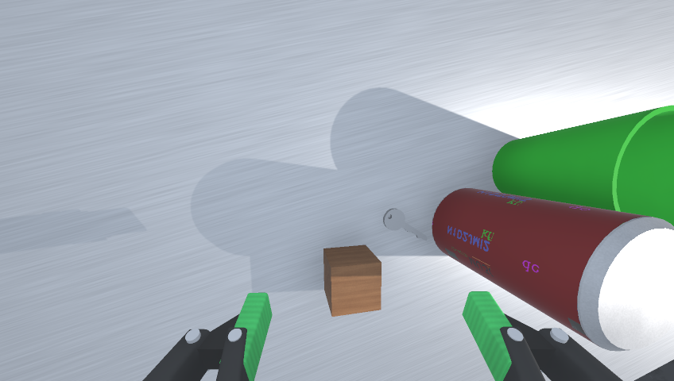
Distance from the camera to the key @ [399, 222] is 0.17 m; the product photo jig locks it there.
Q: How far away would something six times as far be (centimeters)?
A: 102cm
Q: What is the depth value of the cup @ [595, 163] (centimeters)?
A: 11.5cm
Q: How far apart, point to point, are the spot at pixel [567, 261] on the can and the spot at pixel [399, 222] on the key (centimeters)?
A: 9cm
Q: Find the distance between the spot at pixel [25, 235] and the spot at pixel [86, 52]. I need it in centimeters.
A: 10.2cm
